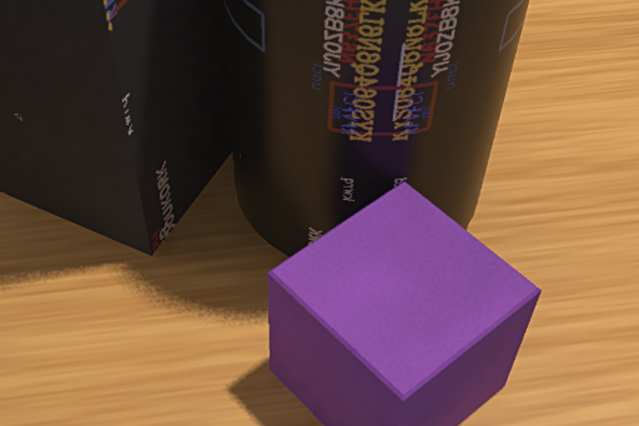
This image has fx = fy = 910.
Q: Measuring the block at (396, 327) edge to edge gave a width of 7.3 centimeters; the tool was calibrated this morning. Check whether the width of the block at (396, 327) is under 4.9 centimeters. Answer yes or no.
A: no
